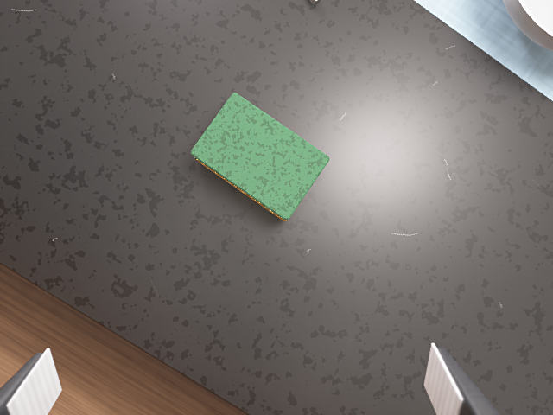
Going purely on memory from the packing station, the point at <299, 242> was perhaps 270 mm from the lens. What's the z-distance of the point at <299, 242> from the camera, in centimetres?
33.1 cm
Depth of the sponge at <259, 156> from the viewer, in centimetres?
30.3 cm
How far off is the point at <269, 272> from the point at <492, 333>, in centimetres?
18.9 cm
